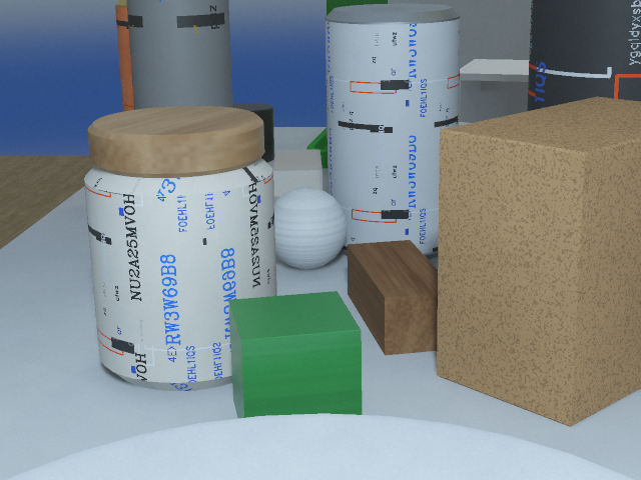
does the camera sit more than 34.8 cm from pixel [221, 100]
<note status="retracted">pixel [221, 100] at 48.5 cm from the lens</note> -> Yes.
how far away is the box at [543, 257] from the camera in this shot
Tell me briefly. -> The camera is 34.4 cm from the box at [543, 257].
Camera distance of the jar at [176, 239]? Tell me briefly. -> Depth: 36.2 cm.
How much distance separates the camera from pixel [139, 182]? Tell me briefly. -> Looks like 36.1 cm.
